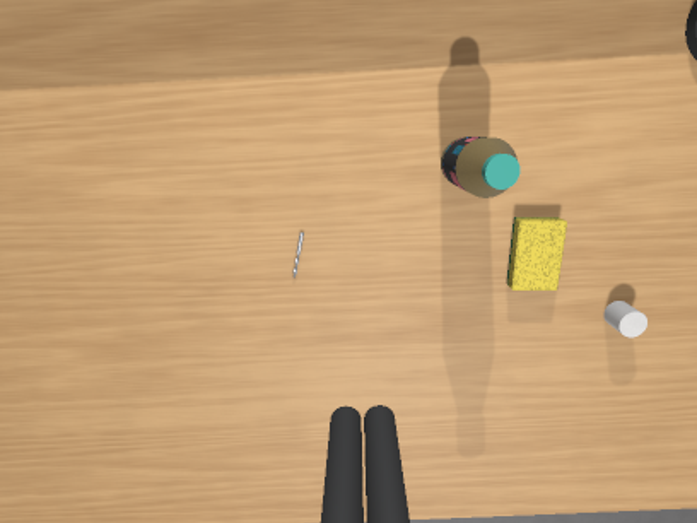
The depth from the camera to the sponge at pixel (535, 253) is 550 mm.
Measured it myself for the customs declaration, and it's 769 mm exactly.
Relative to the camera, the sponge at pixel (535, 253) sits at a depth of 769 mm.
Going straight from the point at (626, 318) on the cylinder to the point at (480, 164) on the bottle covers 431 mm.
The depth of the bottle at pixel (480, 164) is 580 mm.
